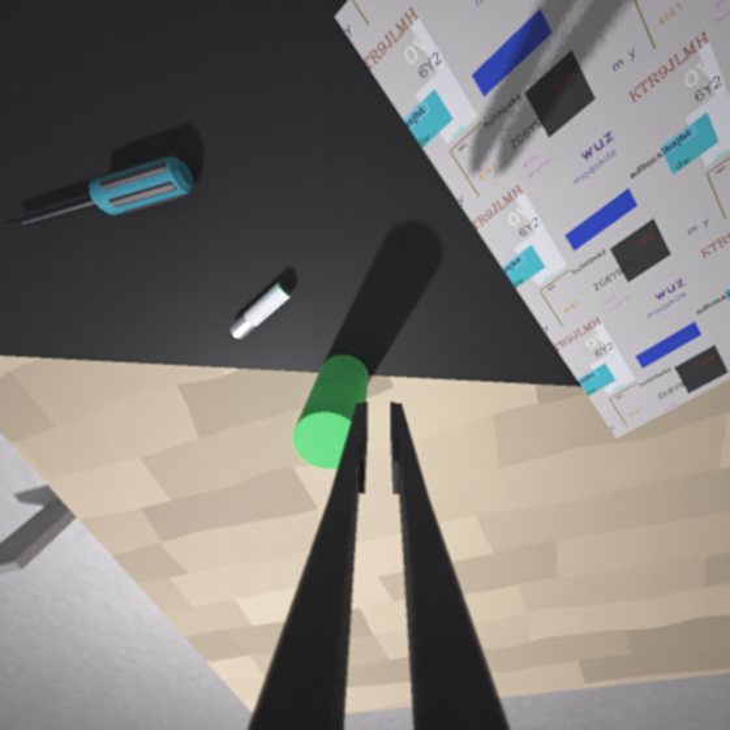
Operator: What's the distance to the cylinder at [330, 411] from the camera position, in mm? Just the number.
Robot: 149
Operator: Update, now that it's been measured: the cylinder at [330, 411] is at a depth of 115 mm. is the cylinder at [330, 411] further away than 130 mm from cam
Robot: Nope.
